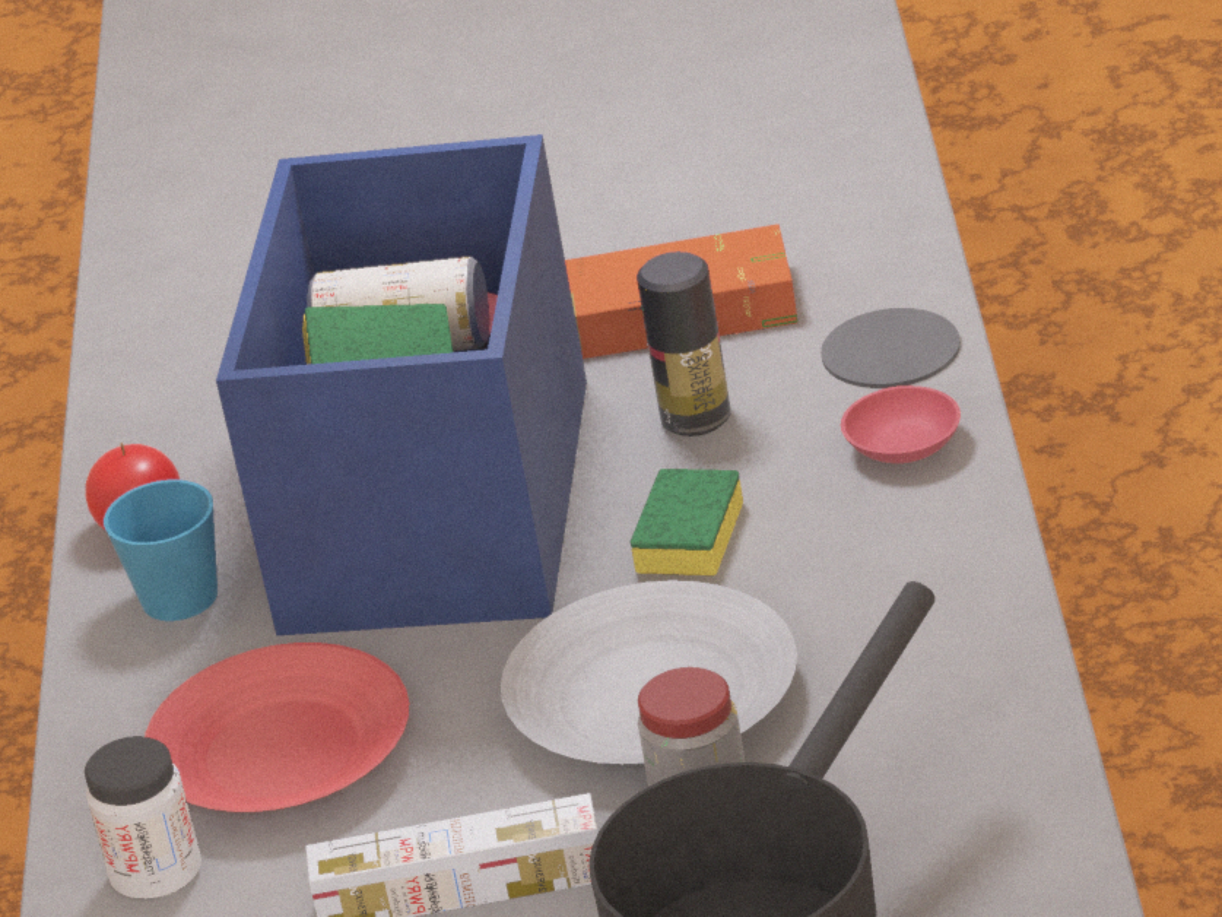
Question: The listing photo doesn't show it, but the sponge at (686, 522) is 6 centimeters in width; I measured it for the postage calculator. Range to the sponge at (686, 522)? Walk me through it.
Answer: Real span = 6.0 cm (given)
Opposite edges: (638, 519), (735, 523)
Span in pixels = sqrt((735 - 638)**2 + (523 - 519)**2) = 97 px
Focal length ~ 4040 px
Depth = focal length * real span / span in pixels = 4040 * 6.0 / 97 = 249.9 cm
